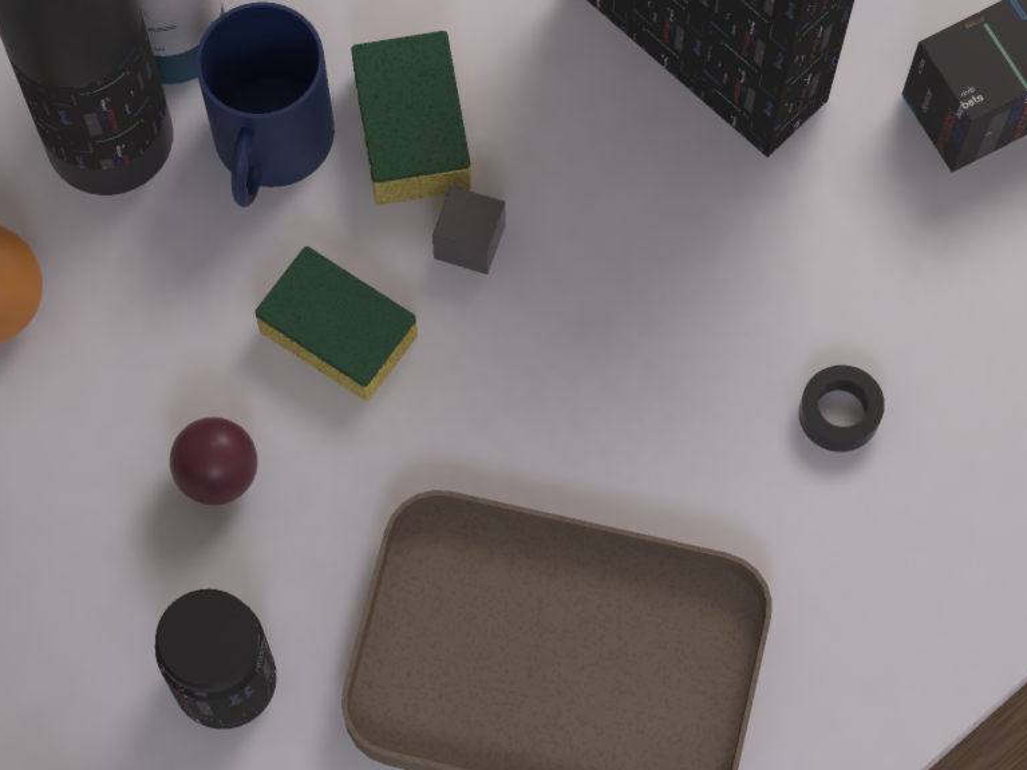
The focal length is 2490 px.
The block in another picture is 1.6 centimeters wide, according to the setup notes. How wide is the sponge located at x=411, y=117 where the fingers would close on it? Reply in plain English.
Somewhere near 6 centimeters.
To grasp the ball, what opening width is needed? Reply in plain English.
5 centimeters, roughly.
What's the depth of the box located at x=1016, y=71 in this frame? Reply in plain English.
That's 159 centimeters.
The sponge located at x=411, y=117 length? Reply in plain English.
Somewhere around 11 centimeters.
